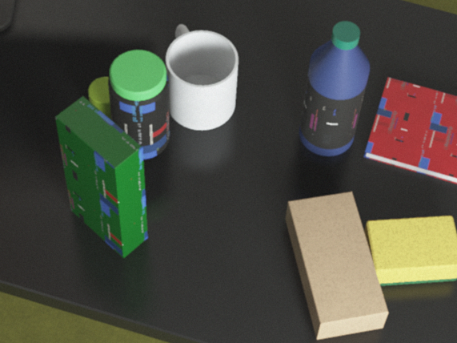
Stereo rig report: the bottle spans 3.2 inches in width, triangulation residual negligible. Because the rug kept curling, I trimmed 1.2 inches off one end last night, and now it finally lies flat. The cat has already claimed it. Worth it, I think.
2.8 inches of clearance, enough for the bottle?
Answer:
No.
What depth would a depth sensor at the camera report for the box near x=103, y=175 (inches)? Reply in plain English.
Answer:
The depth is 53.8 inches.
